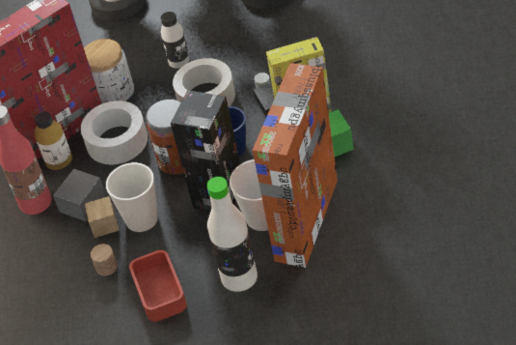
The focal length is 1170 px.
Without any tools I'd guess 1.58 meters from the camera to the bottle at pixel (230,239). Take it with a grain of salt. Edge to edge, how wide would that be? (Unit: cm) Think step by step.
Depth ≈ 180.2 cm
Endpoints: (210, 238), (247, 229)
Size in the image = √((247 - 210)² + (238 - 229)²) = 38 px
Real size = depth × size in the image / focal length = 180.2 × 38 / 1170 = 5.9 cm
